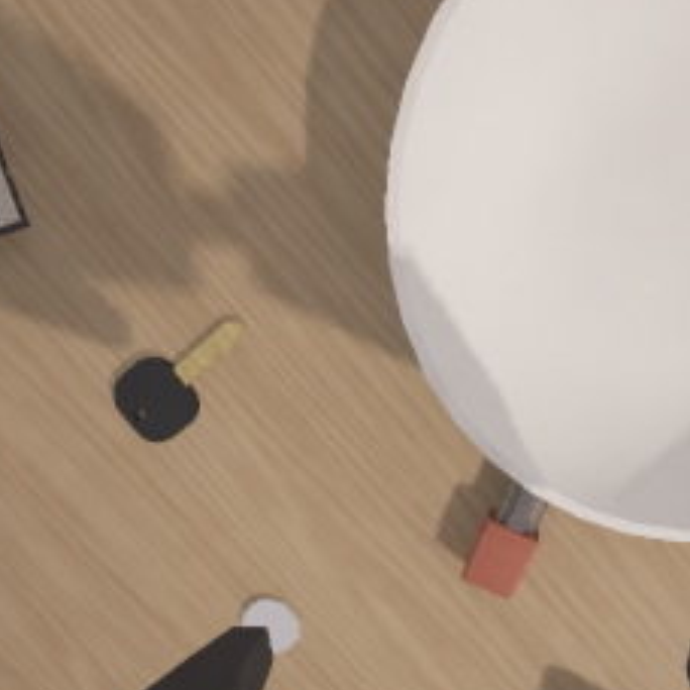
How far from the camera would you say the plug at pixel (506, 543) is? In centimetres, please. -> 15.6 centimetres from the camera.
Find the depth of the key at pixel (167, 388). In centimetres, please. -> Looks like 19.8 centimetres.
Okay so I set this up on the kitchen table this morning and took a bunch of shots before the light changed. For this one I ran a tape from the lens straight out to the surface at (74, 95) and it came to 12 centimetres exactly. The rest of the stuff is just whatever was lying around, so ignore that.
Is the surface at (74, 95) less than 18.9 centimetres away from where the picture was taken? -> Yes.
